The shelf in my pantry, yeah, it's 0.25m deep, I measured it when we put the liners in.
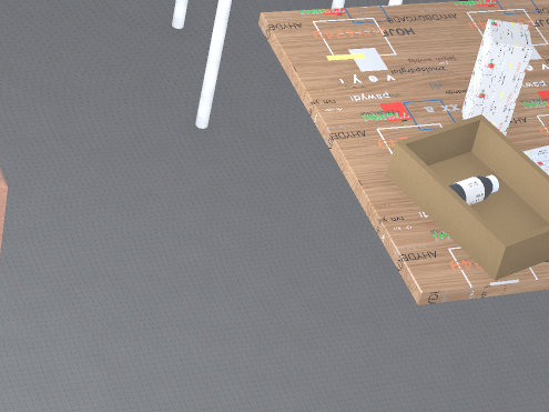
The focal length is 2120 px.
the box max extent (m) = 0.18
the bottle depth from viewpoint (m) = 3.66
